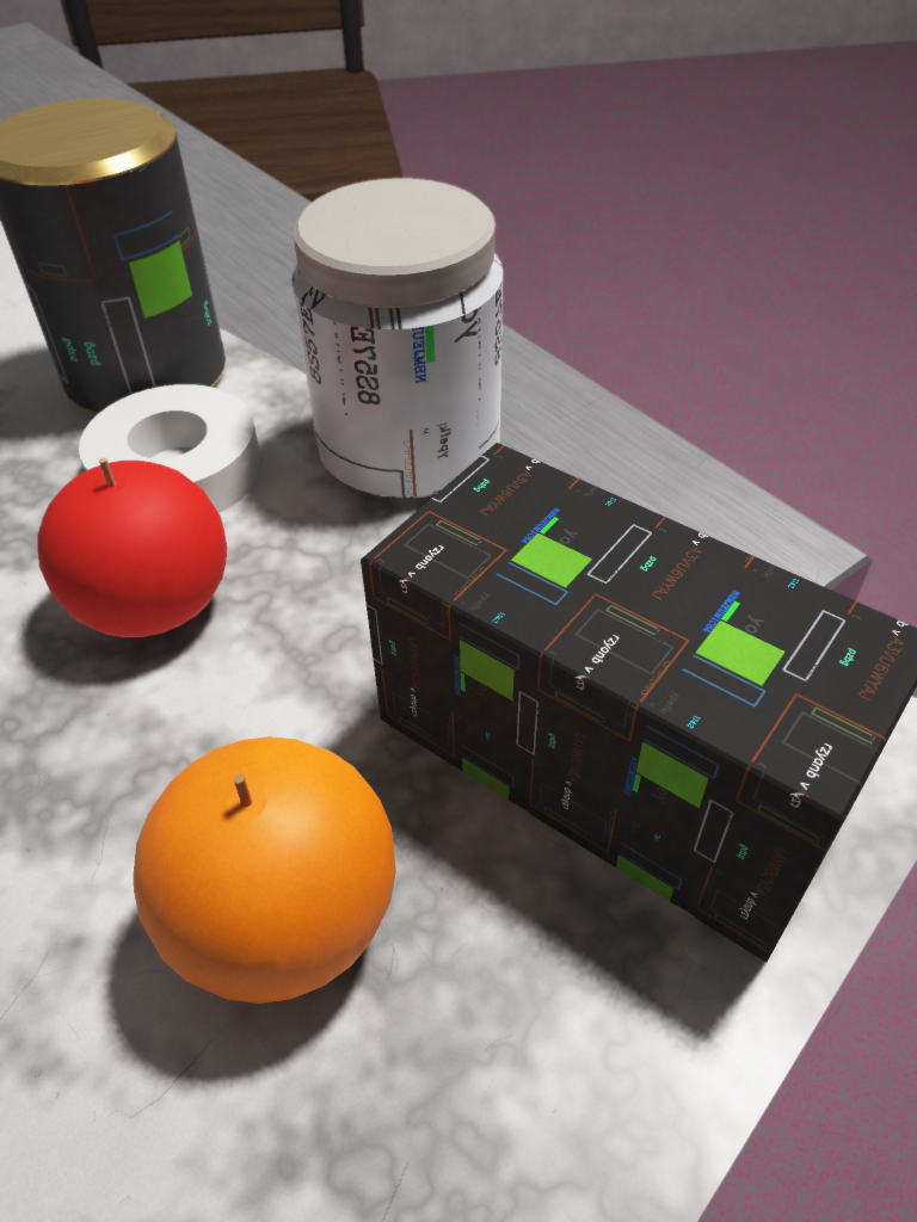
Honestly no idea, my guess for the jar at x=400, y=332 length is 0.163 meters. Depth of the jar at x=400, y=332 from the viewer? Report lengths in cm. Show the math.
Actual size ≈ 11.7 cm
Opposite edges: (397, 179), (397, 498)
Size in the image = 498 − 179 = 319 px
Focal length ≈ 960 px
Distance from the camera = focal length × actual size ÷ size in the image = 960 × 11.7 ÷ 319 = 35.2 cm
